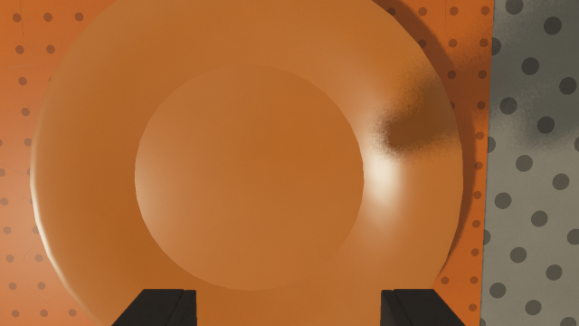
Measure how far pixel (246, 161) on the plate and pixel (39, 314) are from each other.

Around 12 cm.

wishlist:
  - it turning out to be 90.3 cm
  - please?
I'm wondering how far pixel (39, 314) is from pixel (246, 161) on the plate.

Around 12 cm.

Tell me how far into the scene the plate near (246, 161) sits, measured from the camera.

Around 19.6 cm.

